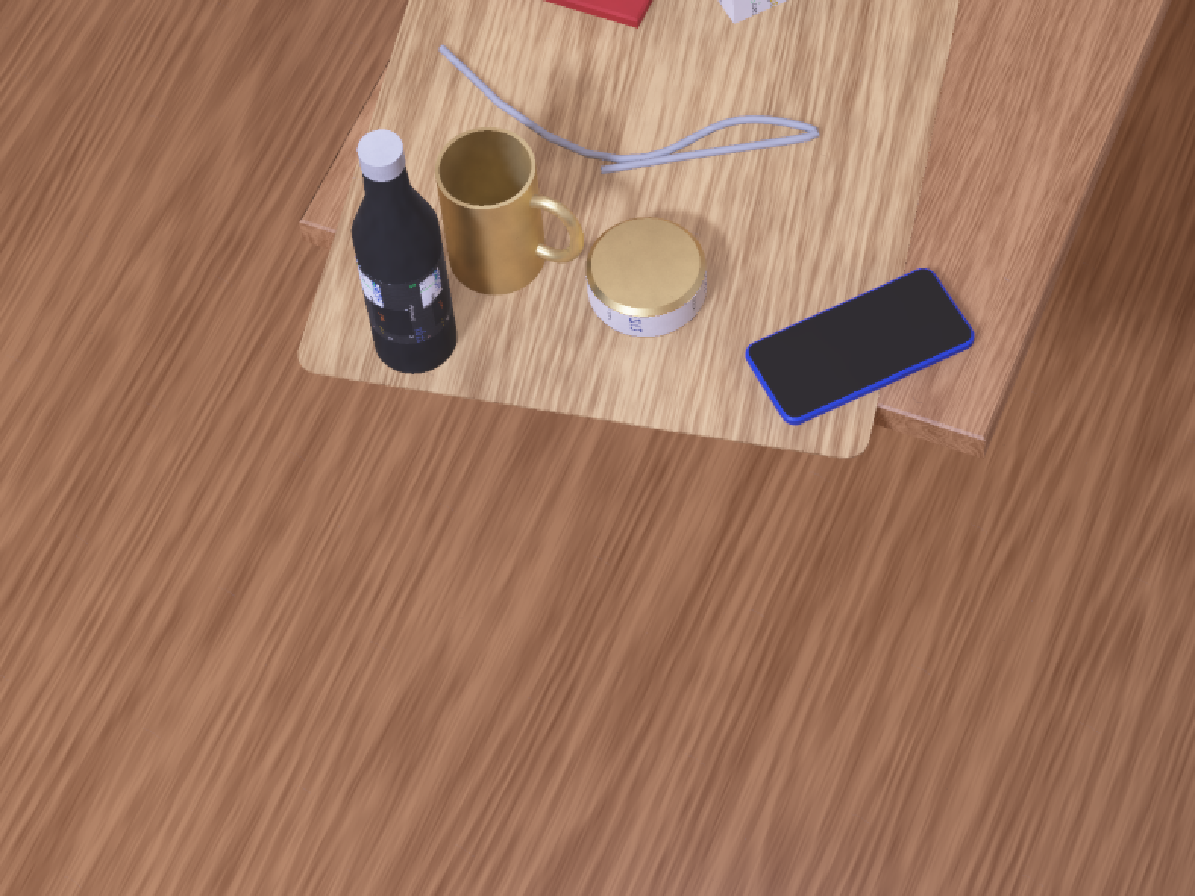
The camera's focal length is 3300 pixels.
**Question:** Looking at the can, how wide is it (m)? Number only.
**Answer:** 0.08

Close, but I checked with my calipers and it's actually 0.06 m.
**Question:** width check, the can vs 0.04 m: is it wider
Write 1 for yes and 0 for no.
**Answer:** 1

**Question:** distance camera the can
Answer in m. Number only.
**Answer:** 1.68

